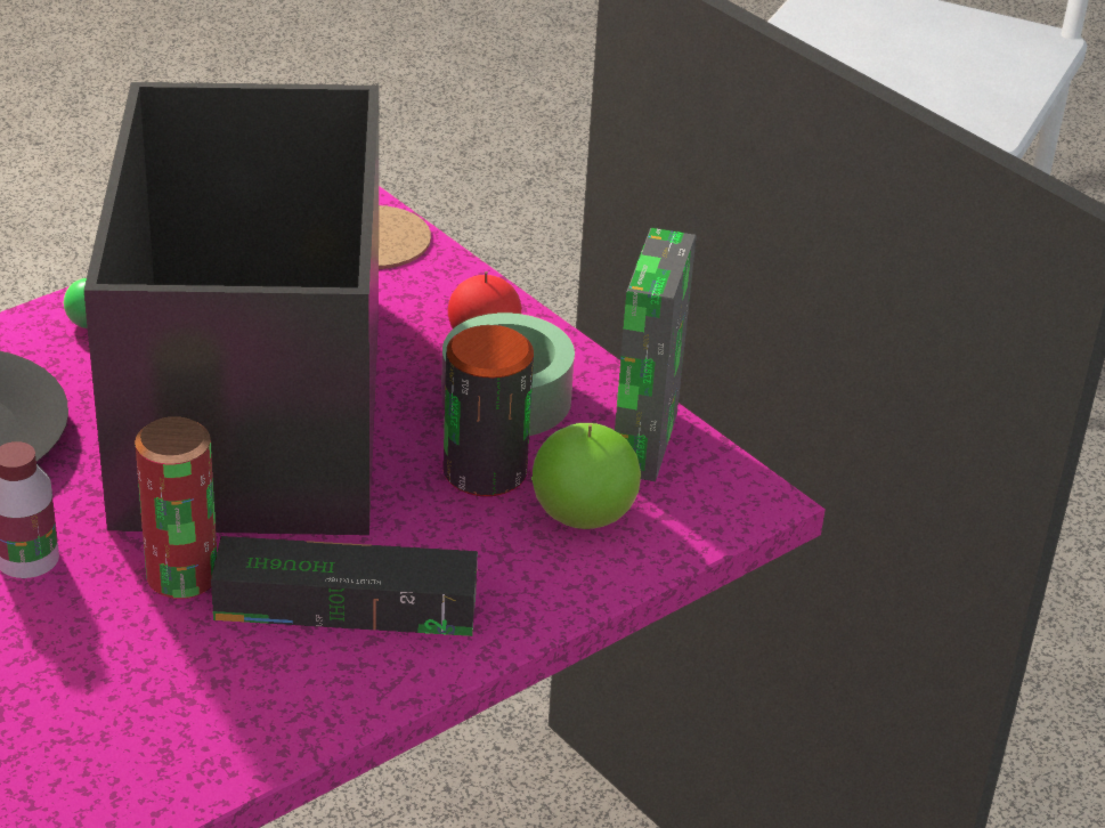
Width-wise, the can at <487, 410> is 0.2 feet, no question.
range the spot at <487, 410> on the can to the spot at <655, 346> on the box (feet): 0.4
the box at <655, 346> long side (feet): 0.6
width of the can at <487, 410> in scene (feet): 0.2
